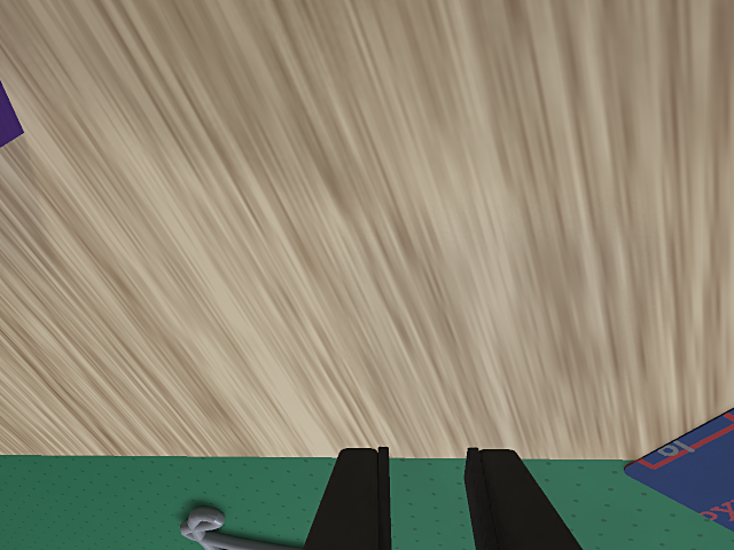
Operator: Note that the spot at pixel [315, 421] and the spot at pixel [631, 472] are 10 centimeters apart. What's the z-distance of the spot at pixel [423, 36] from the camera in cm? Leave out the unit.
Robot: 10
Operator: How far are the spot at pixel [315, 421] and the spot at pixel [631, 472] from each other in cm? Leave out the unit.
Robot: 10
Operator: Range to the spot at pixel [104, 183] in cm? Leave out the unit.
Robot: 15
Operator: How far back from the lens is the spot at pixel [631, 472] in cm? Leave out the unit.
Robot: 17
